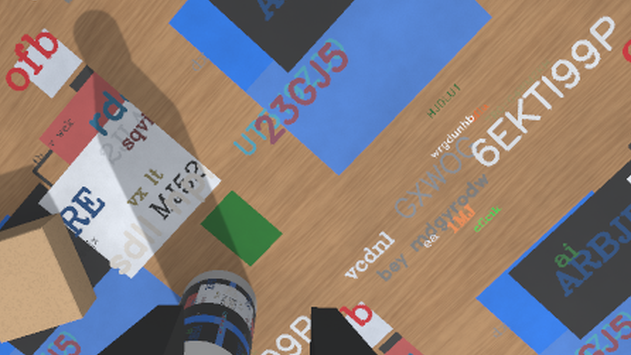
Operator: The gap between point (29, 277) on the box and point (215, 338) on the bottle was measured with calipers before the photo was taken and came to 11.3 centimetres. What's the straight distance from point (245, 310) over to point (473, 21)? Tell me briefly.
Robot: I get 18.7 centimetres.
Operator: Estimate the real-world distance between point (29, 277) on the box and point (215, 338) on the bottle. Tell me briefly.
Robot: According to the information above, 11.3 centimetres.
